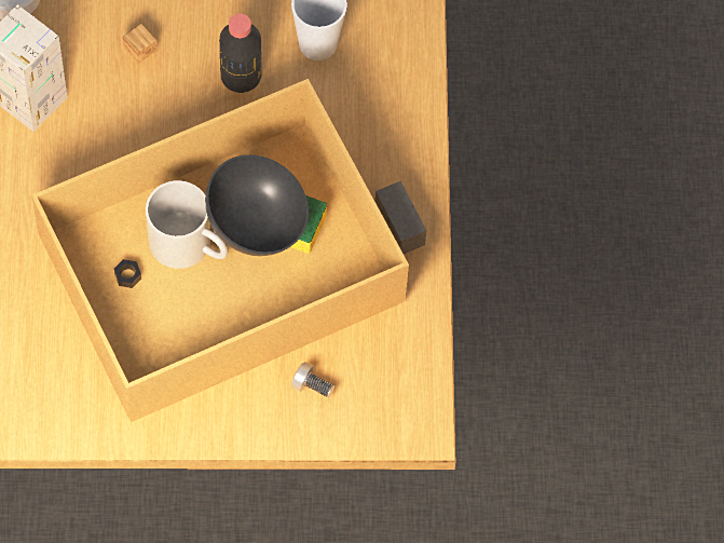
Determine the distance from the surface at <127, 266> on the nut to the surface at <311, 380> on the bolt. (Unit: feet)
roughly 1 ft
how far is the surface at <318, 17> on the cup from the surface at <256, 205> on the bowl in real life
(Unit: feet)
roughly 1 ft
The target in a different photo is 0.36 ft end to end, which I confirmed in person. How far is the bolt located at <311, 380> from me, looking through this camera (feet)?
roughly 12.5 ft
